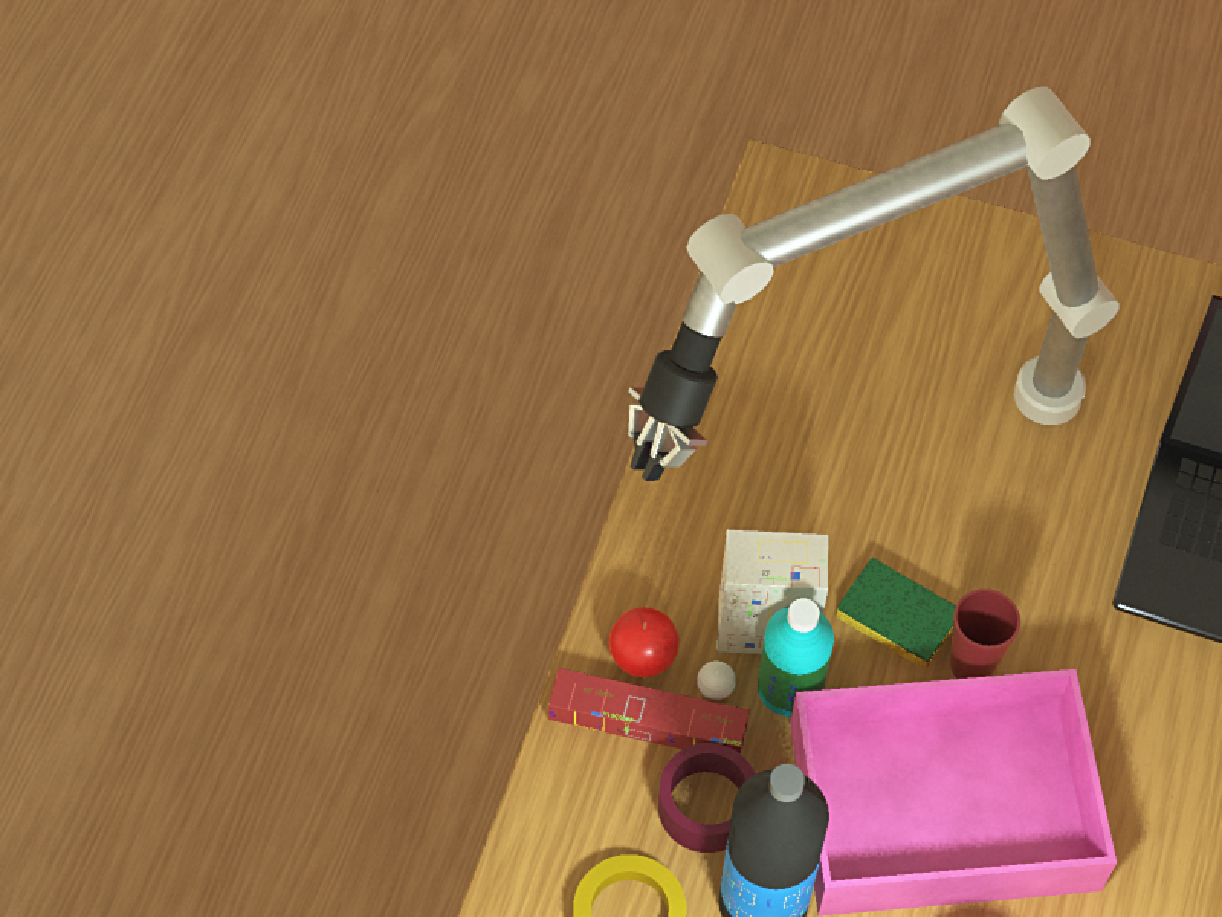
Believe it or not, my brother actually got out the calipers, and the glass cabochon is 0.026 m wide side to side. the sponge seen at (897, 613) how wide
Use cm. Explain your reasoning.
Distance ≈ 258.1 cm
Edge pixels: (880, 643), (915, 582)
Size in pixels = sqrt((915 - 880)^2 + (643 - 582)^2) = 70 px
Focal length ≈ 2480 px
Real size = distance * size in pixels / focal length = 258.1 * 70 / 2480 = 7.3 cm
